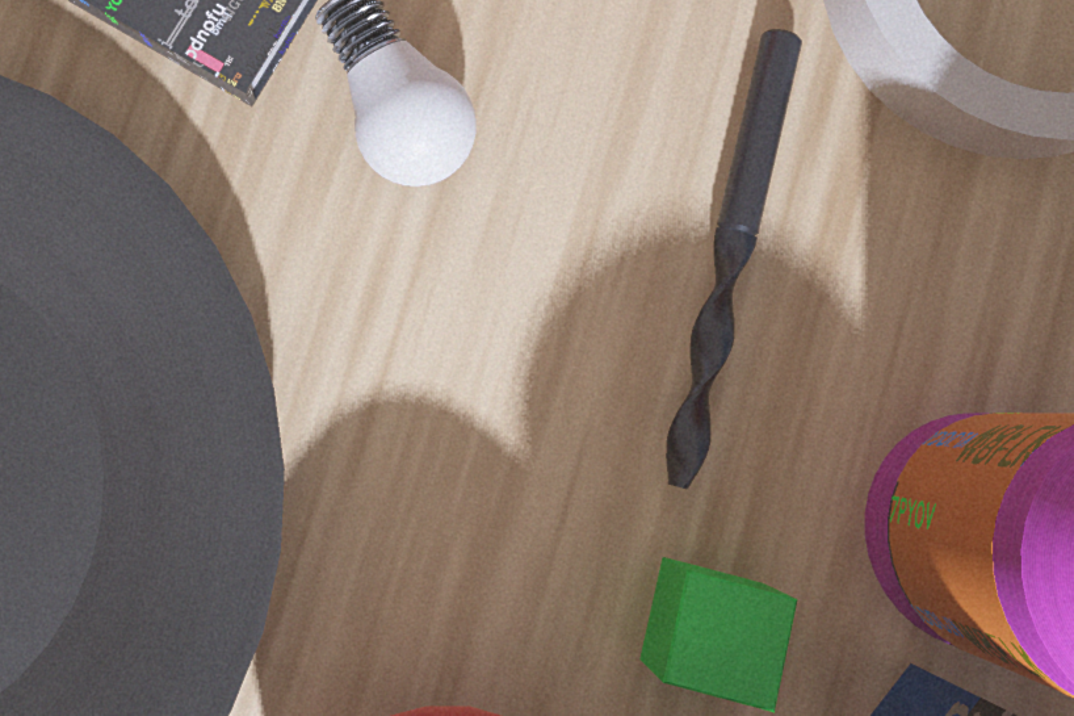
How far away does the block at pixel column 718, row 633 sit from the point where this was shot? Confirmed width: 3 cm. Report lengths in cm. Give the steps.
True size = 3.0 cm (your figure)
Opposite edges: (649, 616), (785, 652)
Size in pixels = √((785 - 649)² + (652 - 616)²) = 141 px
Focal length ≈ 1300 px
Distance = focal length × true size / size in pixels = 1300 × 3.0 / 141 = 27.7 cm
